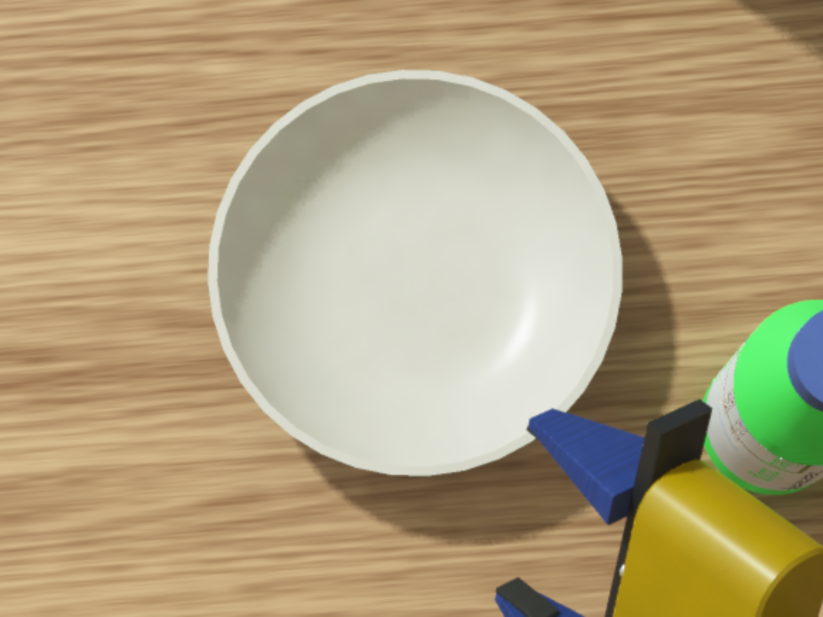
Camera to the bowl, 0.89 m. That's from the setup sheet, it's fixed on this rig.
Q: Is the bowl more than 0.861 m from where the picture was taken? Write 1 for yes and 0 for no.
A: 1
